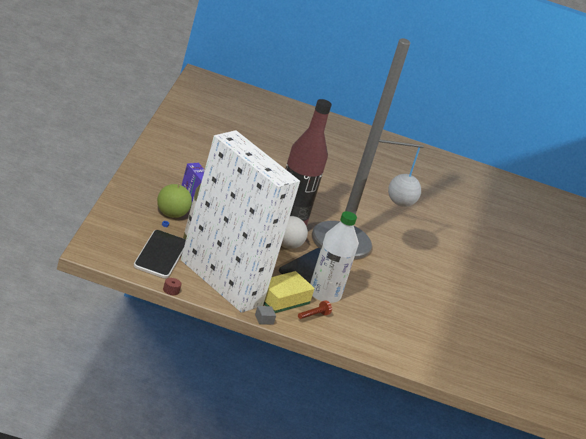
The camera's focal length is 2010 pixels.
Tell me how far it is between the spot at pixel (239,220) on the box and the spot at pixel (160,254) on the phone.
0.22 m

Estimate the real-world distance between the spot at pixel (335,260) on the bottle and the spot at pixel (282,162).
0.53 m

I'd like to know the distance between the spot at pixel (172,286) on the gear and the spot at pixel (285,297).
0.22 m

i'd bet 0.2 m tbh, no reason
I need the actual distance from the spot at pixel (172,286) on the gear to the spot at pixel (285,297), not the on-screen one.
0.22 m

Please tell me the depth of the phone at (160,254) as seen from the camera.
3.94 m

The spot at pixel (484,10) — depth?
4.43 m

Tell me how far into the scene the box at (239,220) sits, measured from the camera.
3.8 m

